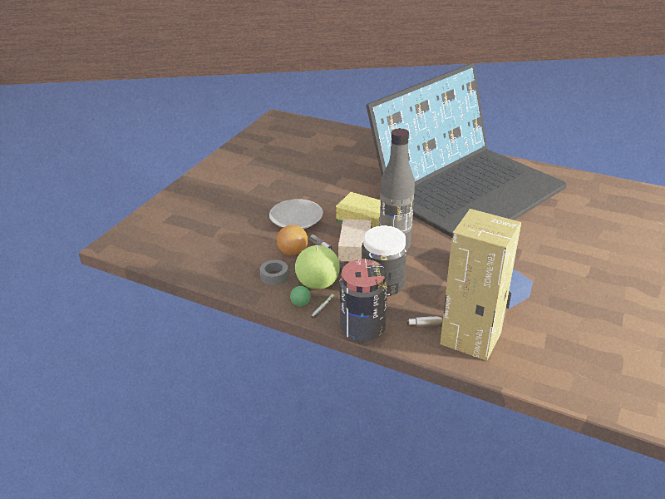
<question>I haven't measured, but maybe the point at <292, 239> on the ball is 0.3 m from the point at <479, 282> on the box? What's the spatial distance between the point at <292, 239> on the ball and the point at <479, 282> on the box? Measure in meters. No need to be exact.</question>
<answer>about 0.39 m</answer>
